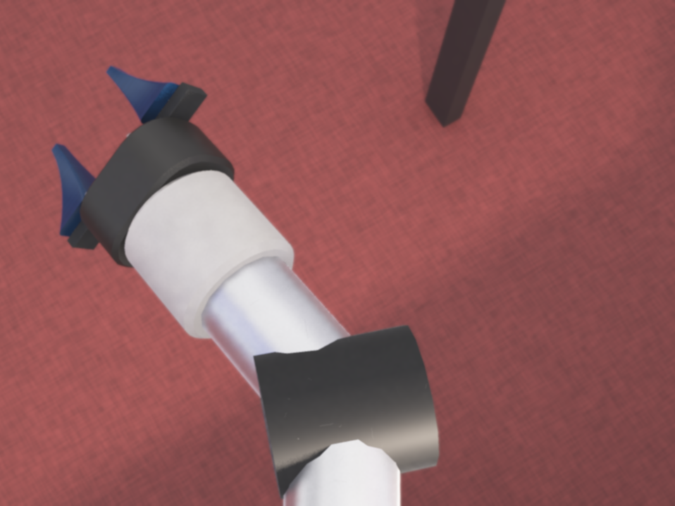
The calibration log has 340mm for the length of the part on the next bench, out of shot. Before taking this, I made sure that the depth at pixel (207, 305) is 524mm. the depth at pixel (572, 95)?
1873mm

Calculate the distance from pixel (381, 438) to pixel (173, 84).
215mm

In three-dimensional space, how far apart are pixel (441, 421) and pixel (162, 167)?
1220mm

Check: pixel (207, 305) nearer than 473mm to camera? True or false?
false

